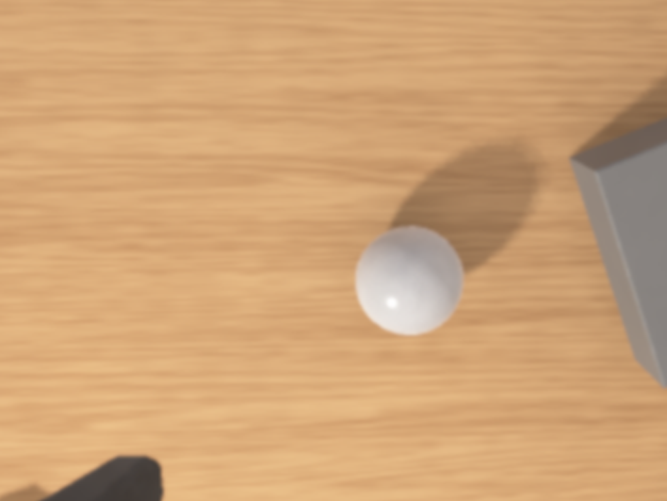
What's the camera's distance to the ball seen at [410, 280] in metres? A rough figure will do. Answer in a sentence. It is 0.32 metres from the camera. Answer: The ball seen at [410, 280] sits 0.32 metres from the camera.
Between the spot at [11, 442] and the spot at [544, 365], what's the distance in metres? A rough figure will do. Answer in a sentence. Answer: Between the spot at [11, 442] and the spot at [544, 365], the distance is 0.19 metres.
